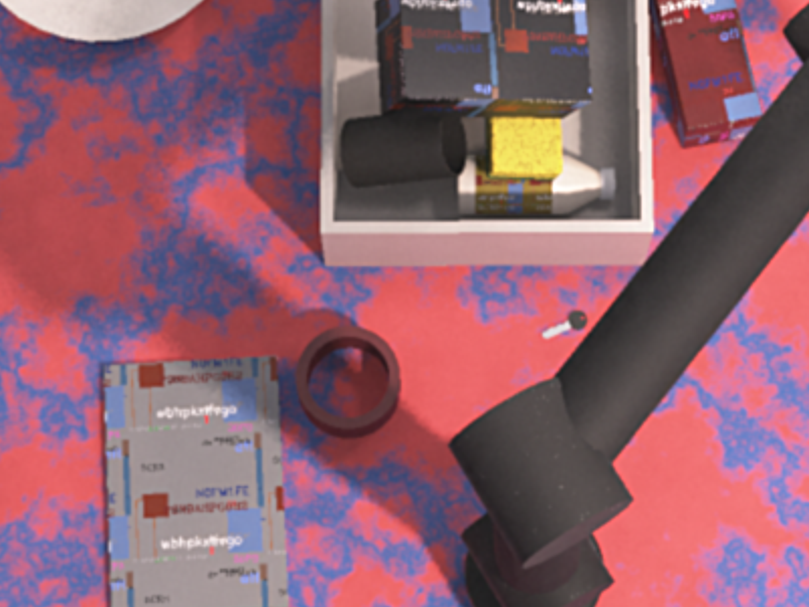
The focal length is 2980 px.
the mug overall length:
0.12 meters
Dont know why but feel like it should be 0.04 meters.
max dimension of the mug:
0.12 meters
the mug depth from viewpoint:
2.73 meters
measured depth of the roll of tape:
2.75 meters
